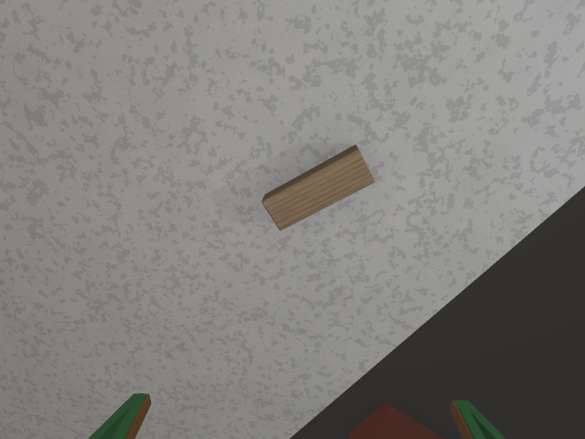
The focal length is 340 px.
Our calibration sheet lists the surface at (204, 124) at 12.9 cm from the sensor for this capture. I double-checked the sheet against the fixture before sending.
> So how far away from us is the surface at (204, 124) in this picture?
12.9 cm.
